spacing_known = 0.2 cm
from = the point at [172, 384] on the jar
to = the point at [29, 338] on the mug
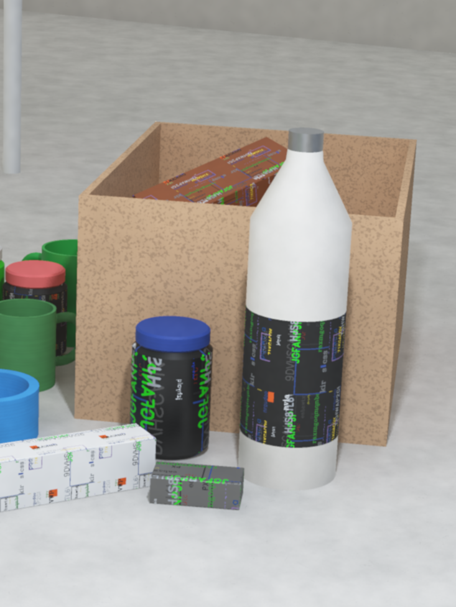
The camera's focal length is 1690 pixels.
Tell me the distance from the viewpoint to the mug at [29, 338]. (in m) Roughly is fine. 1.7 m
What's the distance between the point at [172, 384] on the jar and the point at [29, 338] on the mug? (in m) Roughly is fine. 0.2 cm can't be right. It looks like about 0.2 m.
